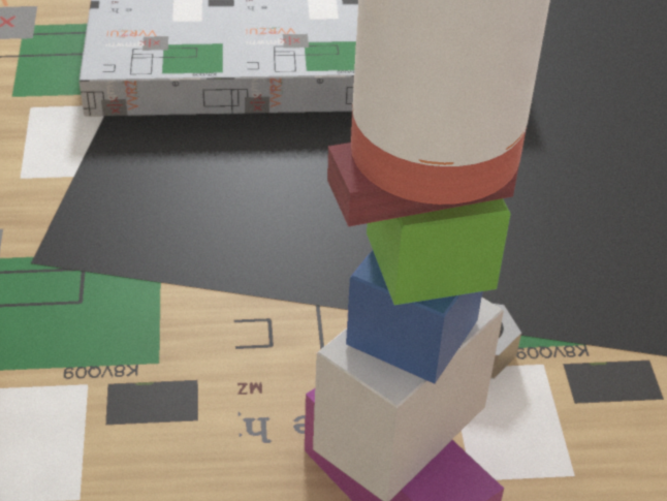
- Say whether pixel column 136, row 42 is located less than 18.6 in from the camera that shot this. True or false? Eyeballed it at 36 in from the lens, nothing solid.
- False.
